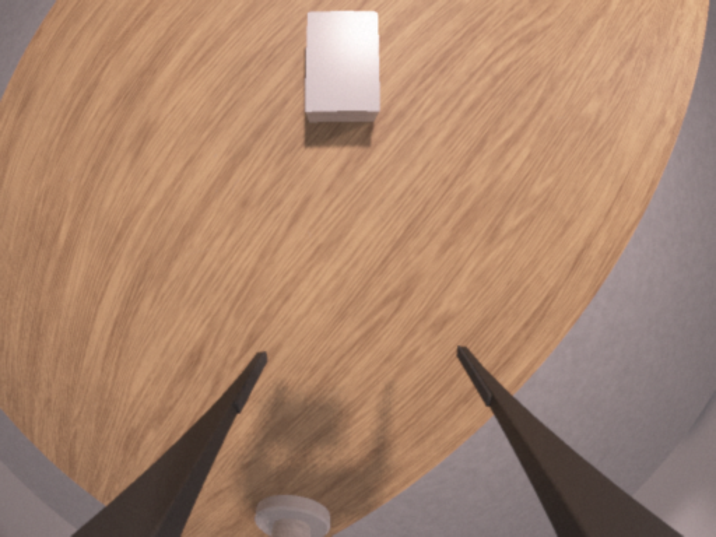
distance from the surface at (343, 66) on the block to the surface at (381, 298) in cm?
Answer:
16.7 cm or so.
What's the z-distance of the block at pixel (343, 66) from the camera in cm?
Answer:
Roughly 17 cm.
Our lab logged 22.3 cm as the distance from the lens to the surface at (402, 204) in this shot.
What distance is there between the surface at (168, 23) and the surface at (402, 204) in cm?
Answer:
25.3 cm
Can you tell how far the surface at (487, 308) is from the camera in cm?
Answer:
It's 24.7 cm away.
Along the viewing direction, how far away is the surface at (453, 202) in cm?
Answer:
22.5 cm.
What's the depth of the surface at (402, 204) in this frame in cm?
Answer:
22.3 cm from the camera.
